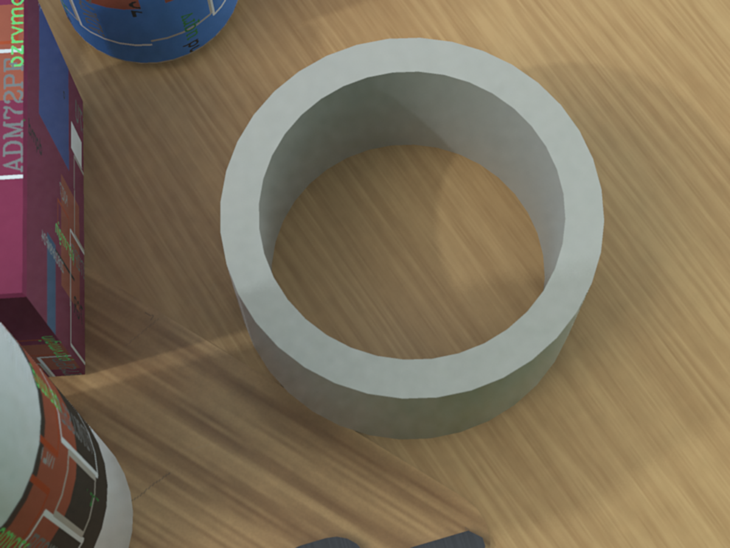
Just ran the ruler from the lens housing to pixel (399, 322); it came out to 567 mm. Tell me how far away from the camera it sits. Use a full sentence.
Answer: The z-distance from the camera to pixel (399, 322) is 567 mm.
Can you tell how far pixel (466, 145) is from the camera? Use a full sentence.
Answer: Measured from the camera, pixel (466, 145) is 575 mm away.
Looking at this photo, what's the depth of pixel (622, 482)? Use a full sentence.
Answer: Pixel (622, 482) is at a depth of 548 mm.
